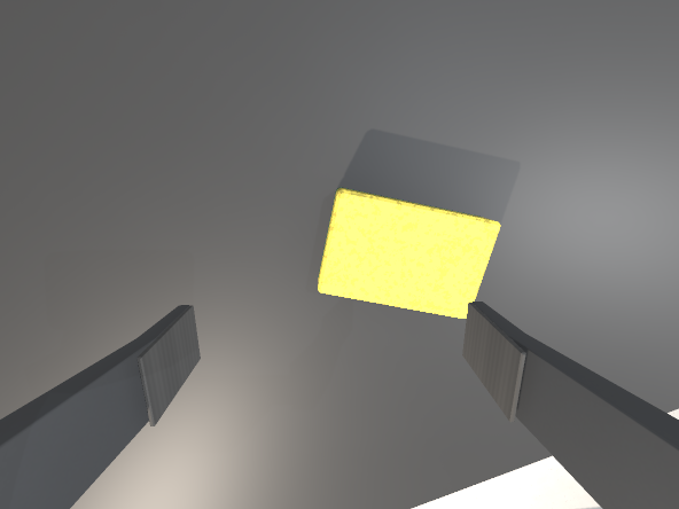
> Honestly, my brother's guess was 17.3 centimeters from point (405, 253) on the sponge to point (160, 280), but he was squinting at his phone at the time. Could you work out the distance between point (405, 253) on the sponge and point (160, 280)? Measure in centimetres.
18.3
